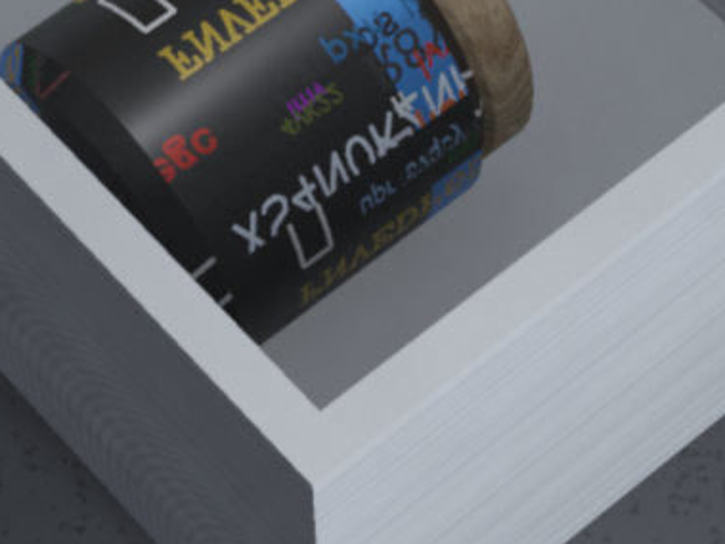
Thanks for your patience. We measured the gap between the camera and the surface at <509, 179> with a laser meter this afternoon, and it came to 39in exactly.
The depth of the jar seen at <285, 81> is 34.6in.
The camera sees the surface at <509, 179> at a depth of 39in.
